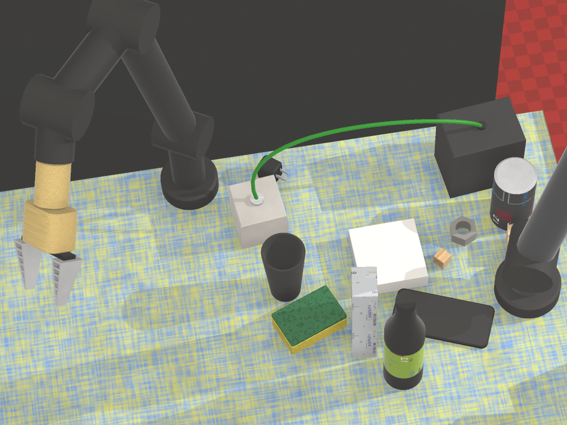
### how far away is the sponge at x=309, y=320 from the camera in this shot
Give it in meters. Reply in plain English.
Estimated at 3.01 m.

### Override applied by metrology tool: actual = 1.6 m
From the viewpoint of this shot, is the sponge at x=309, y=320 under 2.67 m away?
yes

